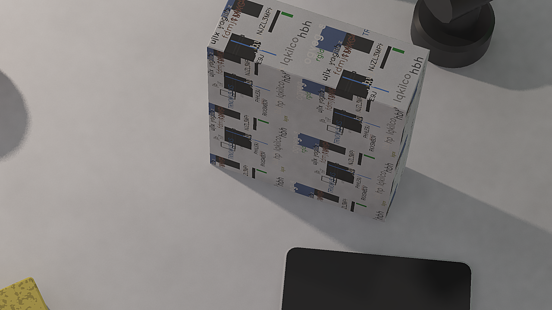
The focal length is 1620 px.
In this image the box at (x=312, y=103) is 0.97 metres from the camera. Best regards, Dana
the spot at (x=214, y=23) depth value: 1.14 metres
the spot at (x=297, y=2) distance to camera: 1.15 metres
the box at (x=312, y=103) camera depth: 0.97 metres
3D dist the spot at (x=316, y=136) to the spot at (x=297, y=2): 0.18 metres
